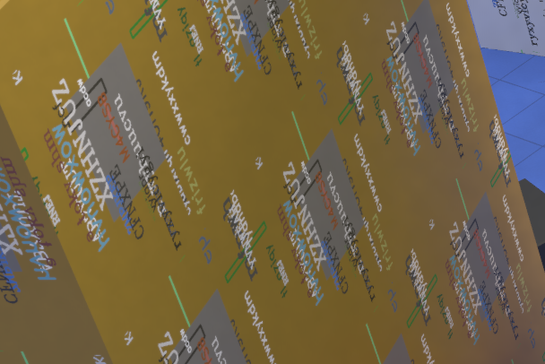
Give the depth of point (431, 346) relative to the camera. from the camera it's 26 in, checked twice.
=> 26 in.
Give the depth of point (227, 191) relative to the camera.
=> 21.8 in.
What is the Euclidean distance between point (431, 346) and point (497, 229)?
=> 2.5 in.
